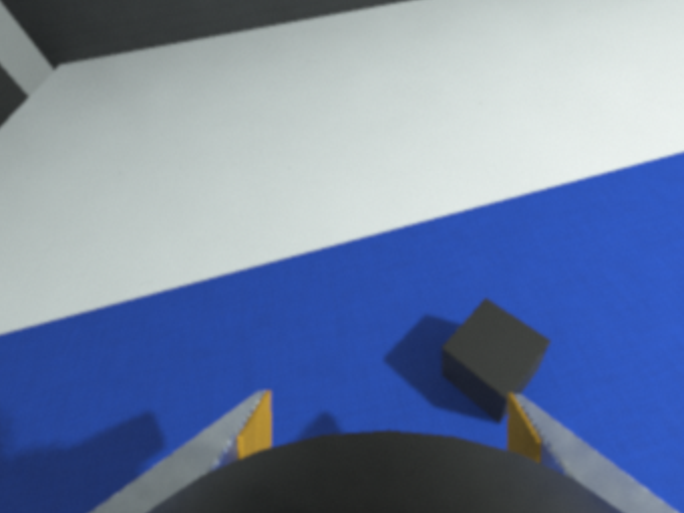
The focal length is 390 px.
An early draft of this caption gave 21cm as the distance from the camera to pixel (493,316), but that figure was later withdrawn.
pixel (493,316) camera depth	16.8cm
